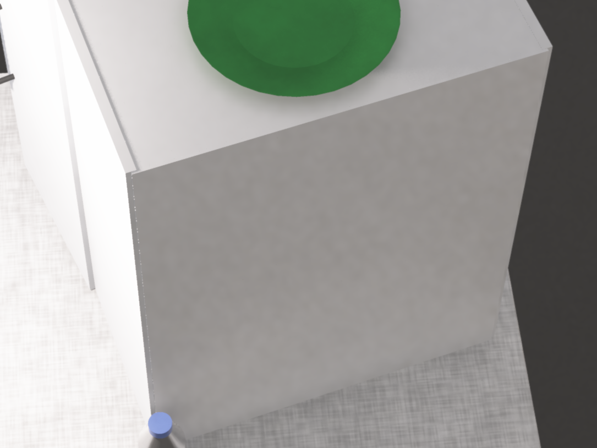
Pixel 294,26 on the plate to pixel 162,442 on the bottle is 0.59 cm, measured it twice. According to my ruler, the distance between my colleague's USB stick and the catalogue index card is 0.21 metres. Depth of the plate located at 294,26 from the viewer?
2.1 metres
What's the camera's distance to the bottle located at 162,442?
2.38 metres
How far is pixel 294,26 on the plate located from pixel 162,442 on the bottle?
That 0.59 cm doesn't fit this picture. I'd estimate 0.59 metres.
